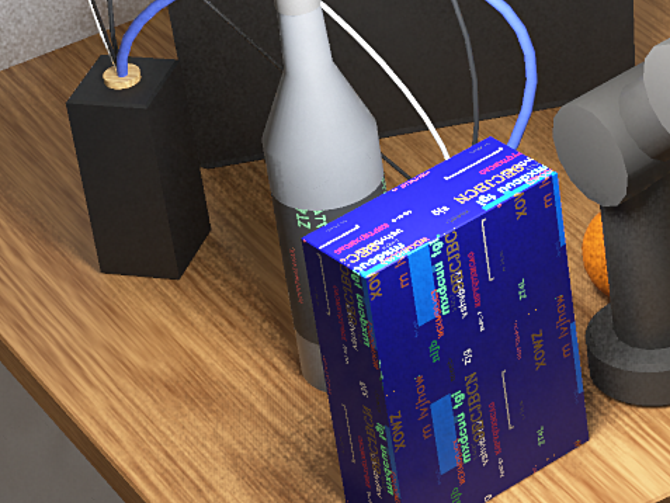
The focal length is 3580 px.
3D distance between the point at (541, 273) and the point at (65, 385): 0.4 meters.
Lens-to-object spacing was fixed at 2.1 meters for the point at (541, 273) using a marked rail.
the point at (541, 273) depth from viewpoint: 2.1 meters.
